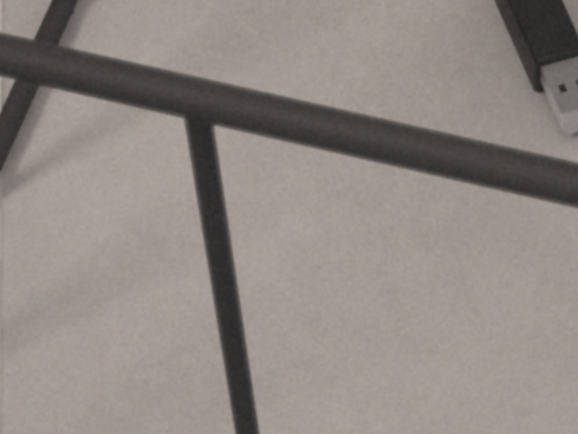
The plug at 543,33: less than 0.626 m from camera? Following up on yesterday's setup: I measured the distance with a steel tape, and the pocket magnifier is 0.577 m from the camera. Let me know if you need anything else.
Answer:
yes
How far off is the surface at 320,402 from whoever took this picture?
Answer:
0.514 m or so.
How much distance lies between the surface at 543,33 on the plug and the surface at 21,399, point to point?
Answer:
That's roughly 0.12 m.
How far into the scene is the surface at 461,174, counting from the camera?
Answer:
Around 0.302 m.
